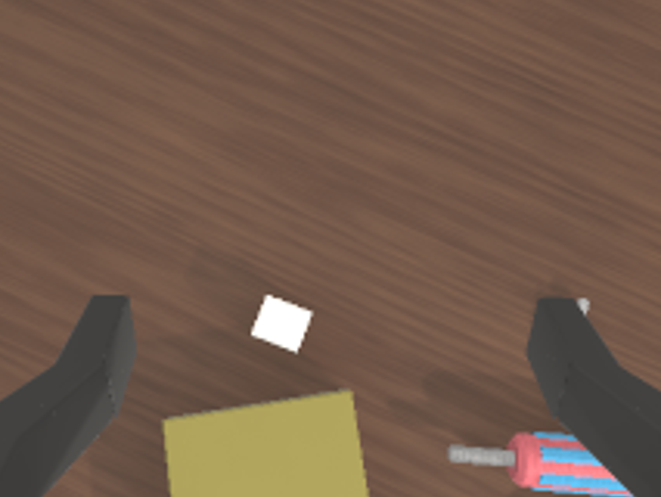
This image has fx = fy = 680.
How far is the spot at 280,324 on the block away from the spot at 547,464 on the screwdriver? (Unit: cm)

14.4cm

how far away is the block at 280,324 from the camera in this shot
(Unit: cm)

34.1cm

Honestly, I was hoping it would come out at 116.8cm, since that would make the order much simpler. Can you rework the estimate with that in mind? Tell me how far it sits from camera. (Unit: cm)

34.1cm

